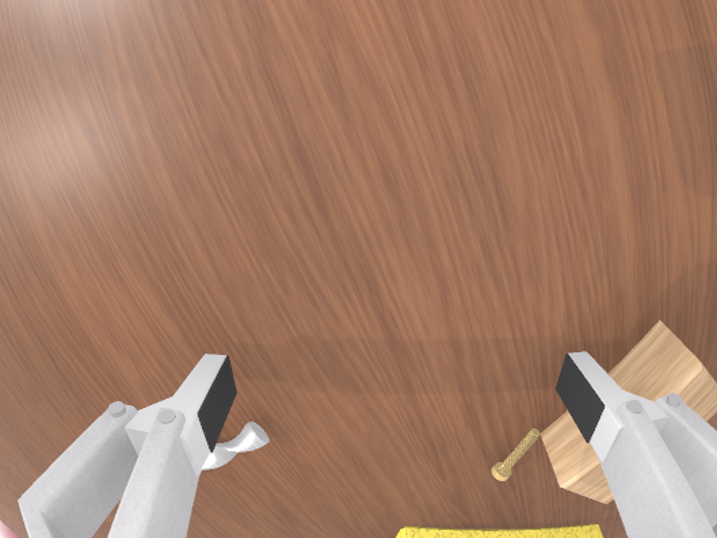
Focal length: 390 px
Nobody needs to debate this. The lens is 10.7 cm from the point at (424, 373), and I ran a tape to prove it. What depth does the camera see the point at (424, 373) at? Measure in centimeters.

10.7 cm

